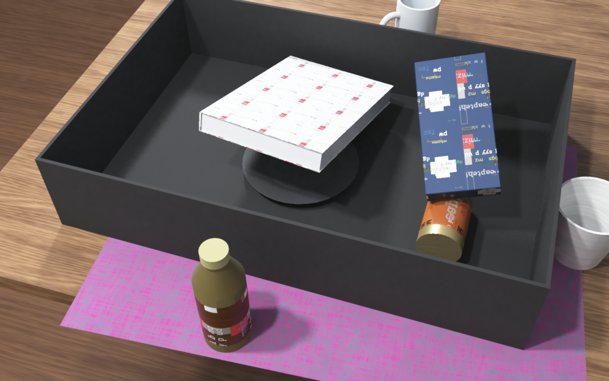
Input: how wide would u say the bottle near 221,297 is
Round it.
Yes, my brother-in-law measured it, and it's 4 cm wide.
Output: 4 cm
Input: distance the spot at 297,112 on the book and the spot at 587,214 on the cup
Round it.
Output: 29 cm
